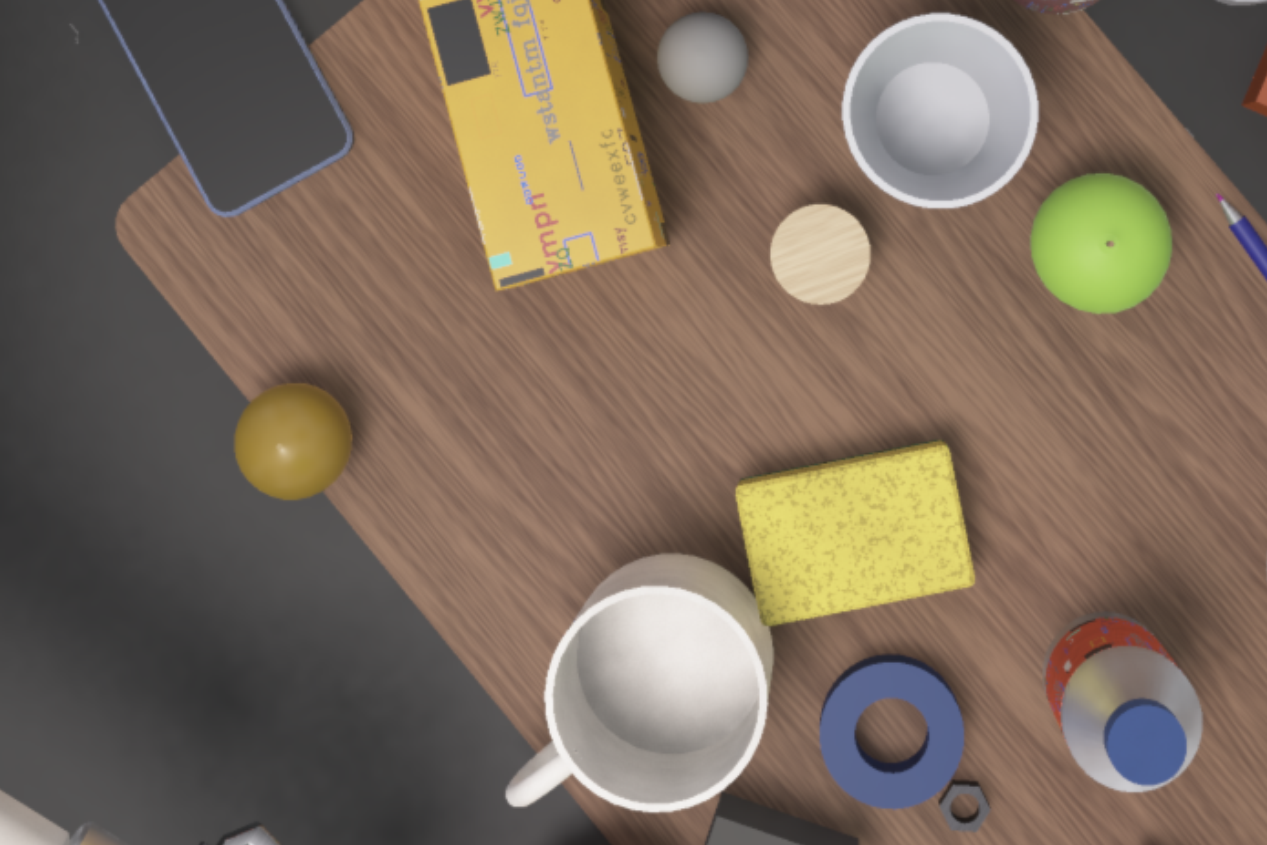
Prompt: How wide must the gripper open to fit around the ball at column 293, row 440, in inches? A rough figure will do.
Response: My estimate is 2 inches.

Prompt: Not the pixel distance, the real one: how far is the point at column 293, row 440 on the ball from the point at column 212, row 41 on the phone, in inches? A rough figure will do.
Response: Close to 7 inches.

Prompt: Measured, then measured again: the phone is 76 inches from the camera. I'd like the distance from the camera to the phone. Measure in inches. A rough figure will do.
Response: Depth: 76 inches.

